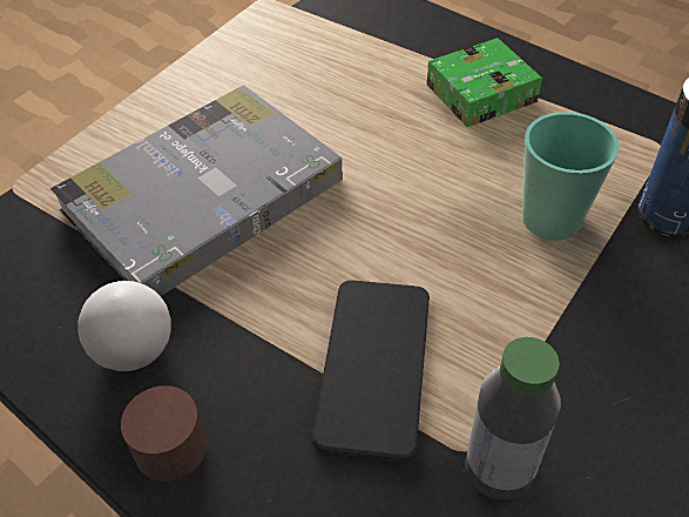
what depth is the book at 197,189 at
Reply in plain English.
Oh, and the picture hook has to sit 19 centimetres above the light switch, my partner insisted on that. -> 66.3 centimetres or so.
